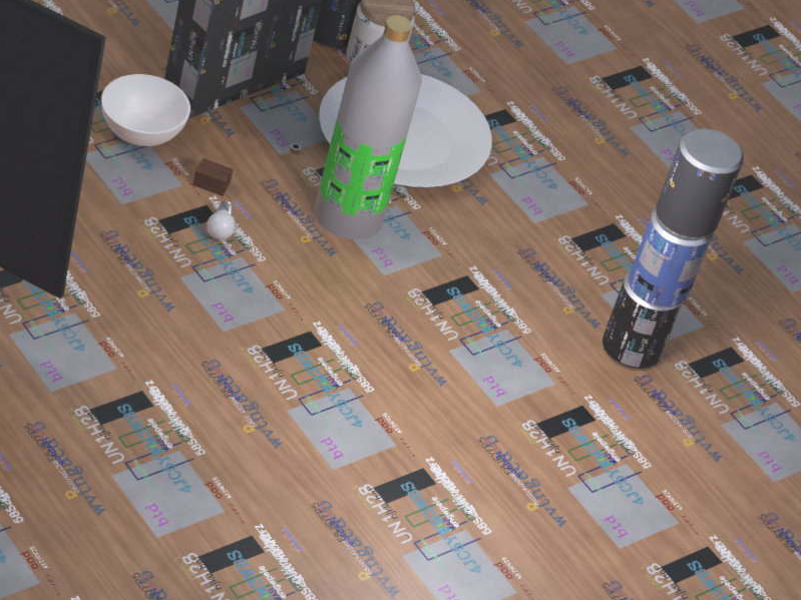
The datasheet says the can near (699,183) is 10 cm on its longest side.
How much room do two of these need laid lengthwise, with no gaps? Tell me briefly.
That would be 20 cm.
